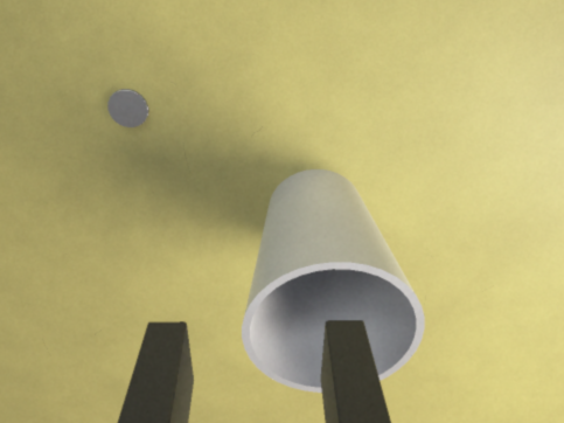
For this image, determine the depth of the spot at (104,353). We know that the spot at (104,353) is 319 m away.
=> That 319 m doesn't fit this picture. I'd estimate 319 millimeters.
